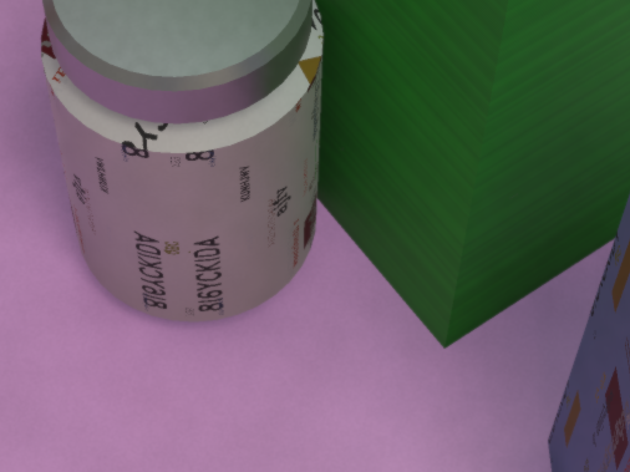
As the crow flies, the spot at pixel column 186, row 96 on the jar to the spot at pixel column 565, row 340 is 0.129 m.
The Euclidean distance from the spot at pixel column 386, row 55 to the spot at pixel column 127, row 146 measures 0.057 m.
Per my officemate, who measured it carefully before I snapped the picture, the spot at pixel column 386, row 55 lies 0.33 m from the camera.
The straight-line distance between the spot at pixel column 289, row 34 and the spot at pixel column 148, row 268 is 0.074 m.
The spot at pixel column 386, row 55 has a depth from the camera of 0.33 m.
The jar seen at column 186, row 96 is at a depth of 0.311 m.
